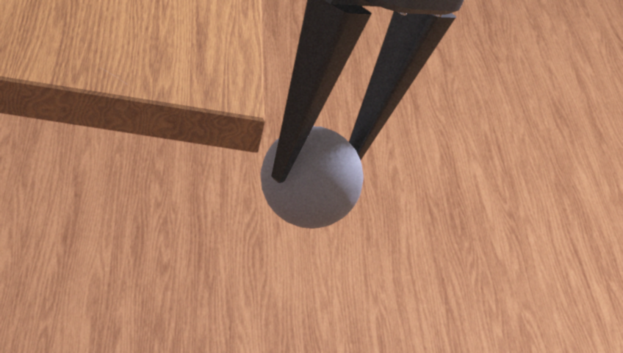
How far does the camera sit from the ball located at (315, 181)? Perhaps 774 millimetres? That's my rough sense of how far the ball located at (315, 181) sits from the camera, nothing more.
~808 millimetres.
